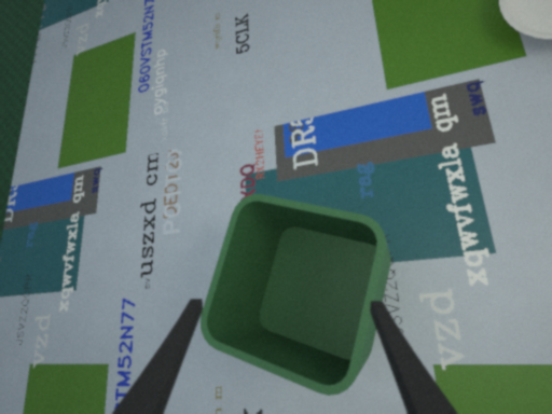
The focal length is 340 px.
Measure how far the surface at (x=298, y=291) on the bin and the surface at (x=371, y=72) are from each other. 8 in.
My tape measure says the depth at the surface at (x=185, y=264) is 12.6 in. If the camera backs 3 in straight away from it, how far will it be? 15.6 in.
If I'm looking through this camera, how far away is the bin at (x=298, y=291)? 10.8 in.
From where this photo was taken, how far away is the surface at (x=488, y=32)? 11 in.
